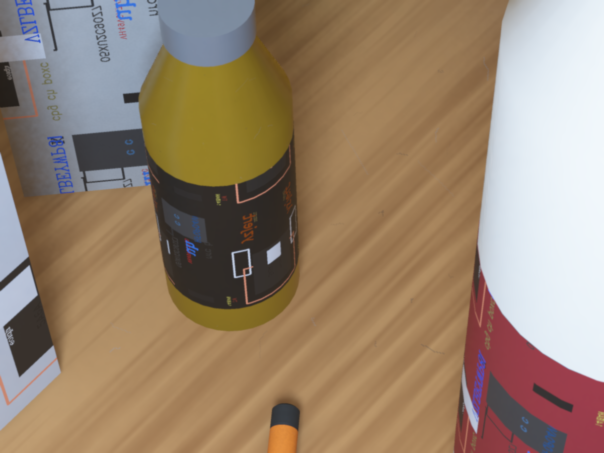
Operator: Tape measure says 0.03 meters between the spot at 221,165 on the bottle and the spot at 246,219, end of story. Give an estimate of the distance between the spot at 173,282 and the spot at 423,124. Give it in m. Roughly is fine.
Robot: 0.12
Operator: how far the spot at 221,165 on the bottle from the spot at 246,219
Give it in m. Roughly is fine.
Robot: 0.03
